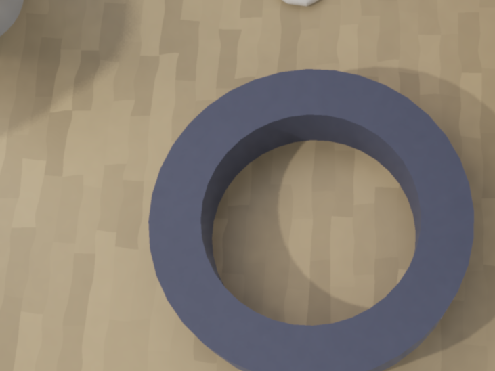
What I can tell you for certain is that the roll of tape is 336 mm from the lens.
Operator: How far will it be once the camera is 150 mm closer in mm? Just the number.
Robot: 186
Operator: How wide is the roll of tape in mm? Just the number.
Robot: 128
